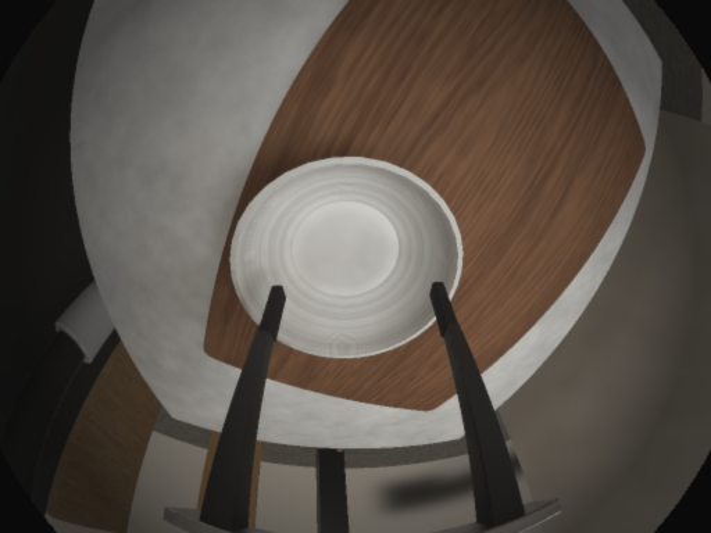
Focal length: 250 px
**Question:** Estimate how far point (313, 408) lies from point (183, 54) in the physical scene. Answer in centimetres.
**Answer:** It comes to 38 cm.

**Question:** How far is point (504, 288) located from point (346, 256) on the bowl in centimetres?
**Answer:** Estimated: 14.7 cm.

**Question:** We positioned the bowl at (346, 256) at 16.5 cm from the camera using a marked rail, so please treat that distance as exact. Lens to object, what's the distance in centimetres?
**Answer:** That's 16.5 cm.

